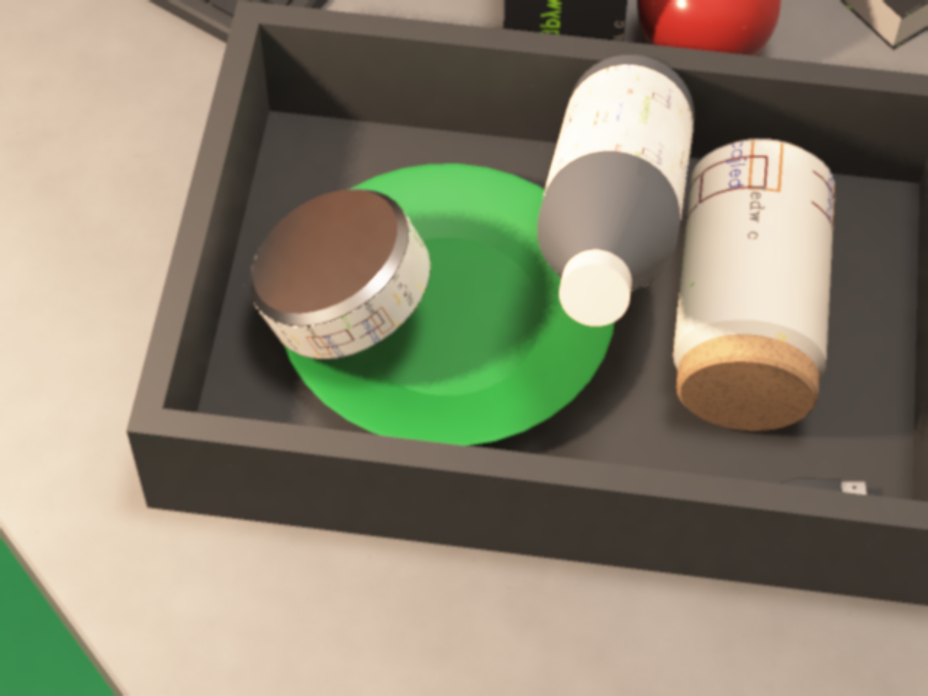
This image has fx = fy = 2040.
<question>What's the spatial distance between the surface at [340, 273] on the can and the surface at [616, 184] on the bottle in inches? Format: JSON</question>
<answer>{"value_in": 5.8}</answer>
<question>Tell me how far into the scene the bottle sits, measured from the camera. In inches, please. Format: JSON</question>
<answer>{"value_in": 35.8}</answer>
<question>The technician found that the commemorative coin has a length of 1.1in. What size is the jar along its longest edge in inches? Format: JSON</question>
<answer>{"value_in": 5.7}</answer>
